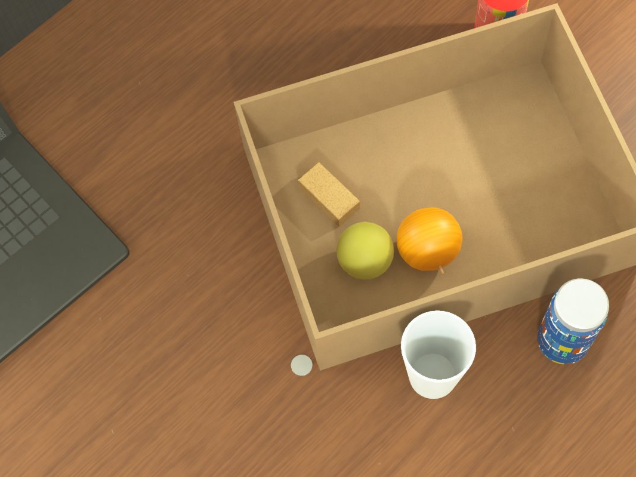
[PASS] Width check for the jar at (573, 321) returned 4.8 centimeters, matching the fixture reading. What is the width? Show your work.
True span = 4.8 cm (given)
So the width is 4.8 cm.
